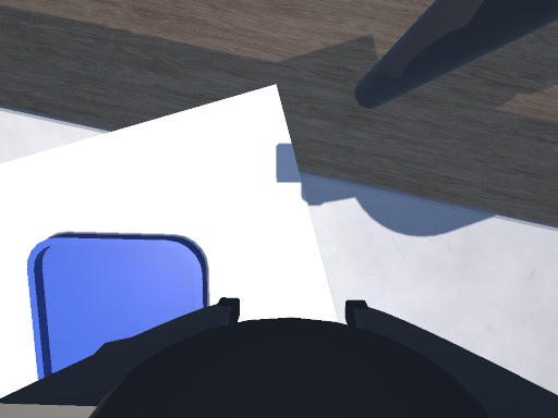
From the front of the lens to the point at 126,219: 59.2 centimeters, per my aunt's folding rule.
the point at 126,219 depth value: 59.2 centimeters
